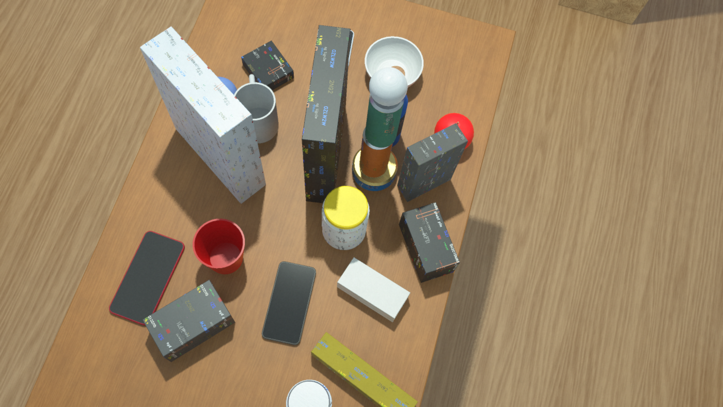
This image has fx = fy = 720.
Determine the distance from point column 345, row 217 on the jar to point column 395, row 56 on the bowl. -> About 41.8 cm.
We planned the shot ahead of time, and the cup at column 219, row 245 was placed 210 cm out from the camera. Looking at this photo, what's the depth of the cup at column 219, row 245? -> 210 cm.
